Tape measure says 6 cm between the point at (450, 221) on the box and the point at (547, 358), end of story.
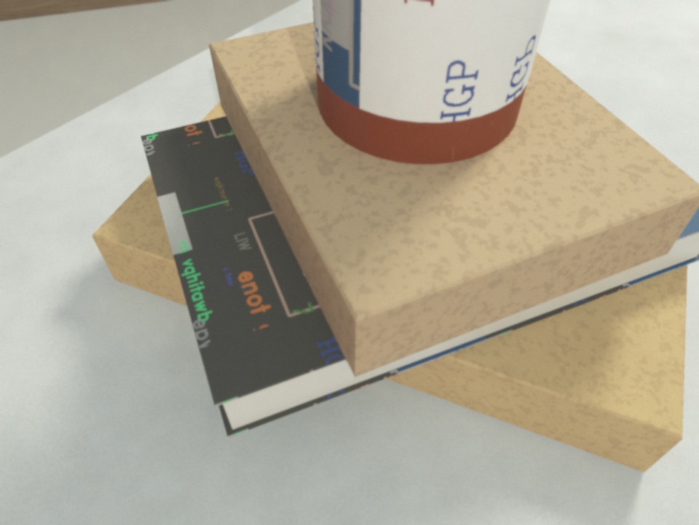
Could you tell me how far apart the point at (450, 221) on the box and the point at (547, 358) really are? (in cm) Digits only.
6
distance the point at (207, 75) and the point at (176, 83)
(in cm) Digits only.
1.8
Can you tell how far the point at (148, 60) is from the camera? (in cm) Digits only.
176
